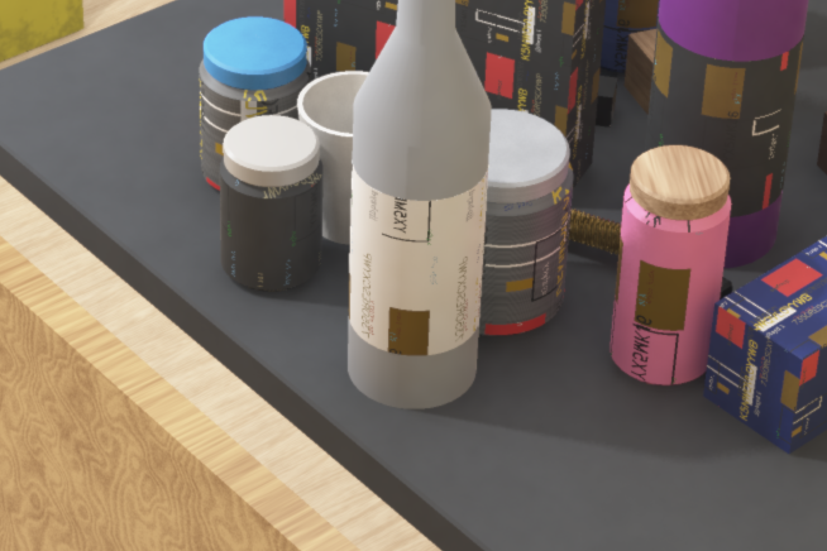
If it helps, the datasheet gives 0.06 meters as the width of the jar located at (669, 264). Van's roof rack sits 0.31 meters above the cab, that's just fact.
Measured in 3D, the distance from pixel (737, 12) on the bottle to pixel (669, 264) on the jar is 0.16 meters.
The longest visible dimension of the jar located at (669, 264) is 0.15 meters.
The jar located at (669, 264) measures 0.06 meters across.
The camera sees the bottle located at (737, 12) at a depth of 1.61 meters.
